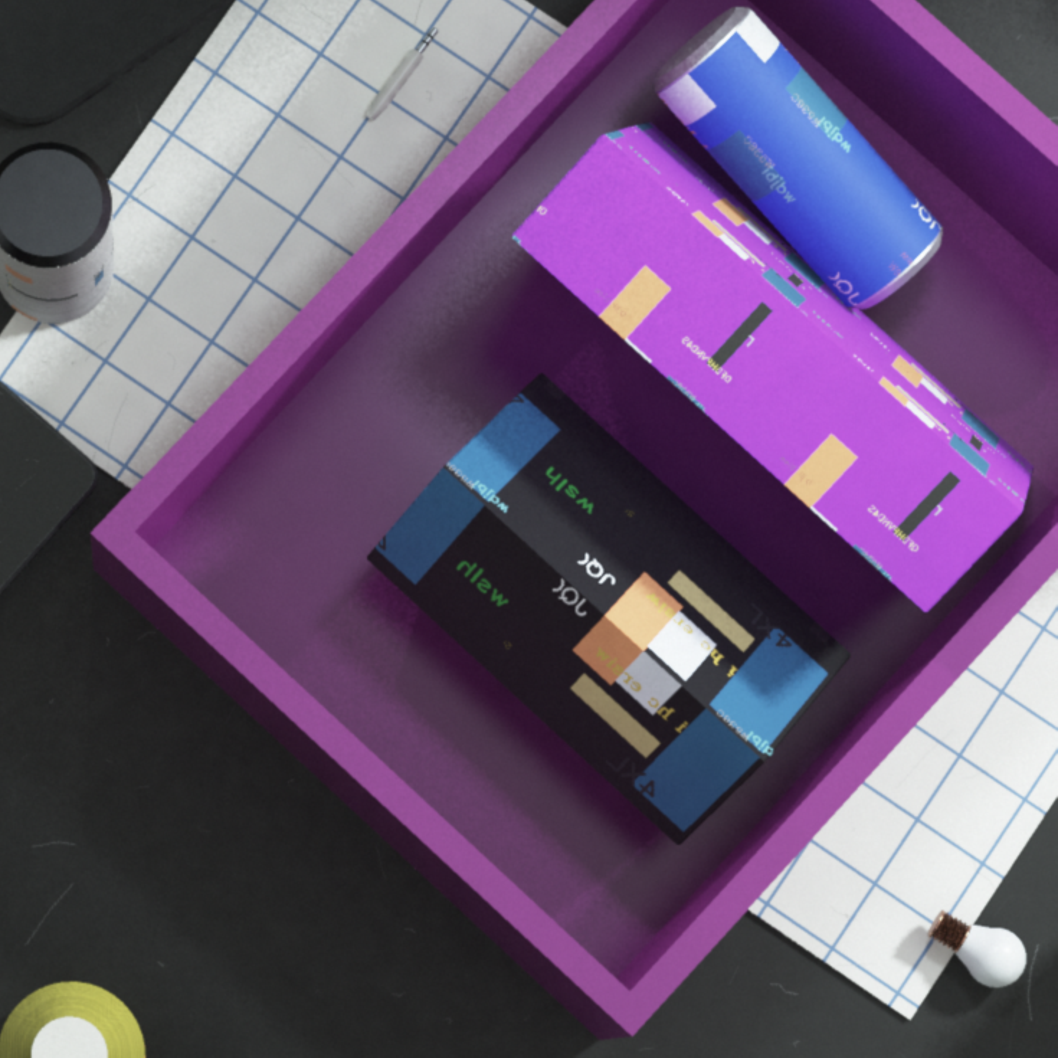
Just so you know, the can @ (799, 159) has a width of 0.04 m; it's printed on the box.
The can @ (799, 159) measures 0.04 m across.
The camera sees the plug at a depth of 1.41 m.
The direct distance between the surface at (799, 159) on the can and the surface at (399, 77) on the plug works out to 0.15 m.
